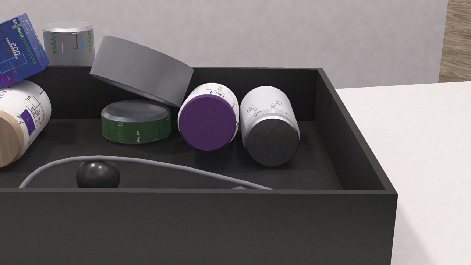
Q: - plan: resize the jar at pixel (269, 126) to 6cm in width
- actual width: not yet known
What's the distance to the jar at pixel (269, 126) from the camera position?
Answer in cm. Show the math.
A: True size ≈ 6.2 cm
Edges: (241, 129), (296, 123)
Size in pixels = √((296 - 241)² + (129 - 123)²) = 55 px
Focal length ≈ 660 px
Depth = focal length · true size / size in pixels = 660 · 6.2 / 55 = 74.4 cm
